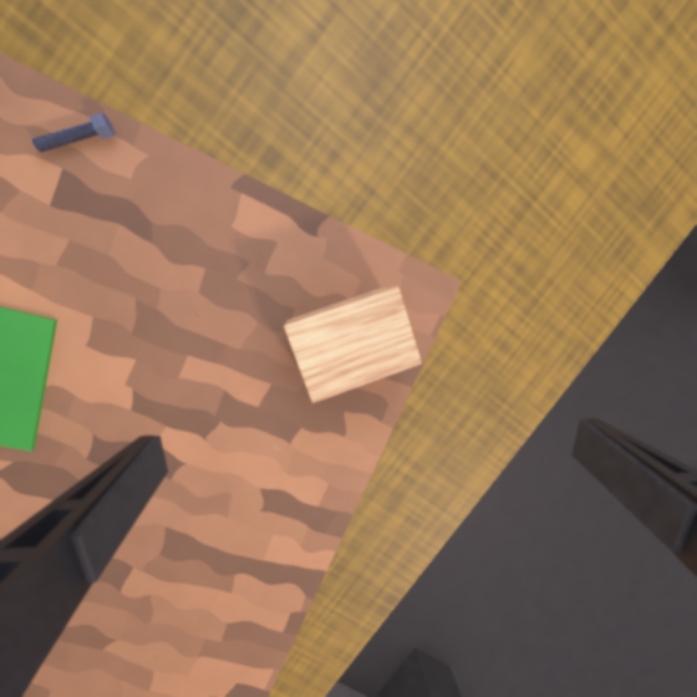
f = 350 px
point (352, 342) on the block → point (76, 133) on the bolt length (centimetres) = 16
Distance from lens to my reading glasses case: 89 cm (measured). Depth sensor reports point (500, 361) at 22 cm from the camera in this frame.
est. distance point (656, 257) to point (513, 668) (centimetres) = 194
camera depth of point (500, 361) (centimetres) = 22
